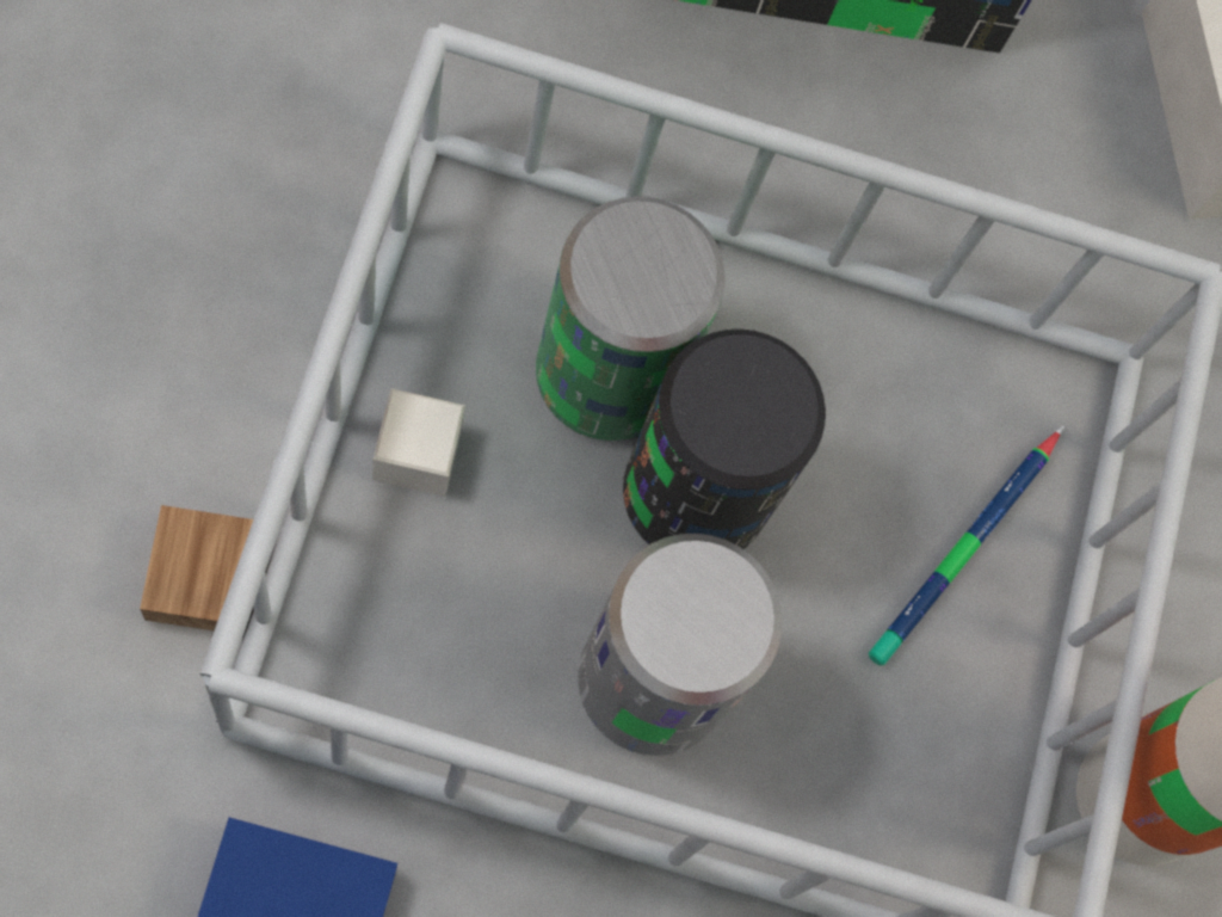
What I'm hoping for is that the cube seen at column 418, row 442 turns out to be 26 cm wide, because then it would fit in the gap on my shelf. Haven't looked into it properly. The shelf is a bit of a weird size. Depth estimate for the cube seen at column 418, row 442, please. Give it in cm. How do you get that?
Actual size: about 3.2 cm
Opposite edges: (380, 433), (454, 451)
Apparent size = sqrt((454 - 380)^2 + (451 - 433)^2) = 76 px
Focal length: about 2080 px
Distance = focal length * actual size / apparent size = 2080 * 3.2 / 76 = 87.6 cm
